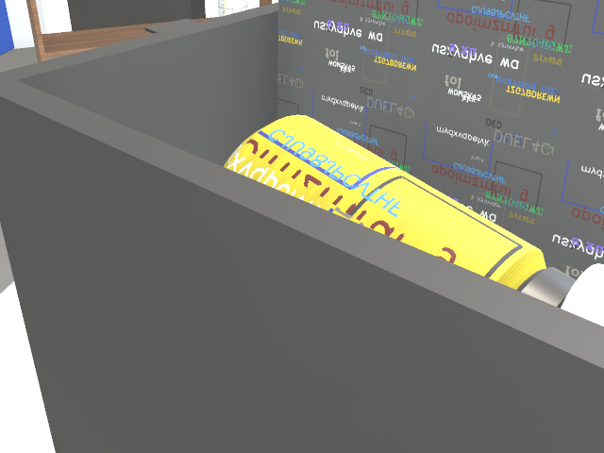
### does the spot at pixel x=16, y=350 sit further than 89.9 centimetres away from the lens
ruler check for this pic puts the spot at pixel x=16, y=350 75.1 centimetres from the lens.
nope

